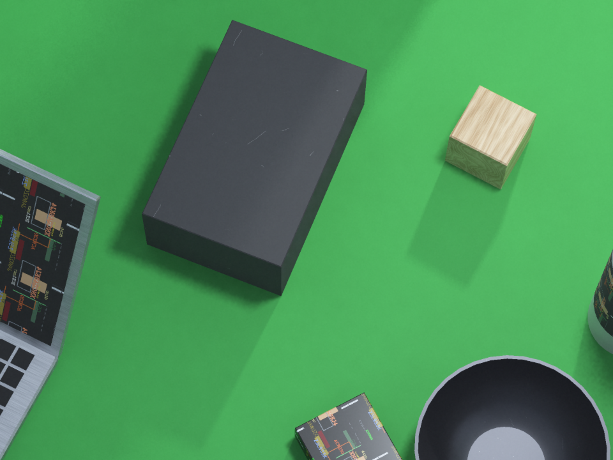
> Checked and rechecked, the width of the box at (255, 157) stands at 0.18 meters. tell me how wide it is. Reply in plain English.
The span of the box at (255, 157) from edge to edge is 0.18 meters.
